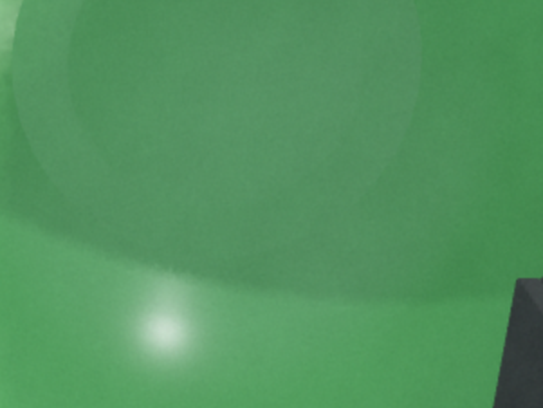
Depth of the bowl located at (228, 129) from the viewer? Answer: 18.9 cm
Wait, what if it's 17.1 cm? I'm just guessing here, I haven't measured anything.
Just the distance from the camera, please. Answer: 18.9 cm
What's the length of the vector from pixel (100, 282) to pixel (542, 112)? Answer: 7.1 cm
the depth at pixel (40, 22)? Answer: 18 cm
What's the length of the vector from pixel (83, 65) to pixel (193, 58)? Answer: 1.7 cm
